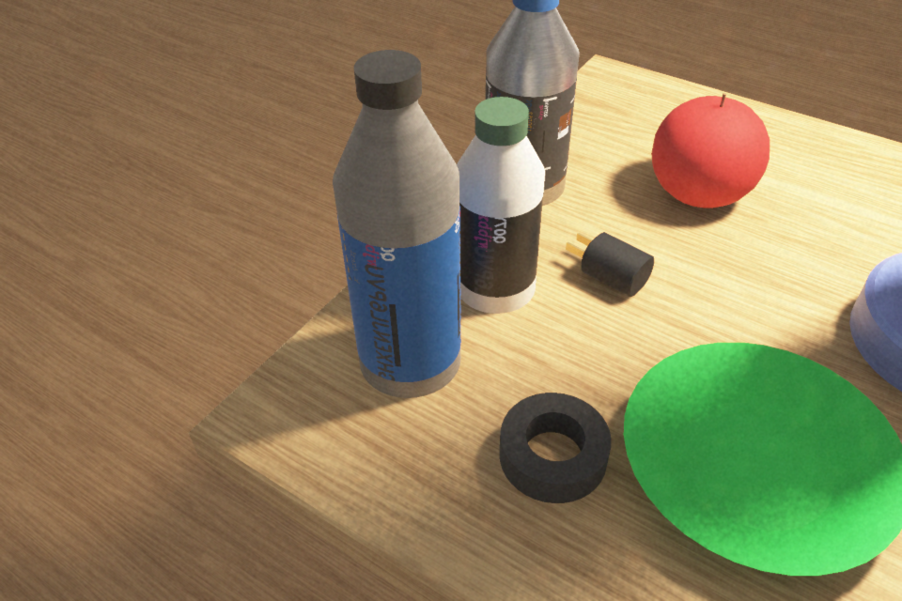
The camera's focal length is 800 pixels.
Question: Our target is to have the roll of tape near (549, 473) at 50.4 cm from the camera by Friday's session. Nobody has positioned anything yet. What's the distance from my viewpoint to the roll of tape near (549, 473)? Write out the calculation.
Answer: Physical size ≈ 5.8 cm
Opposite edges: (500, 438), (608, 456)
Size in pixels = √((608 - 500)² + (456 - 438)²) = 109 px
Distance from the camera = focal length × physical size / size in pixels = 800 × 5.8 / 109 = 42.6 cm
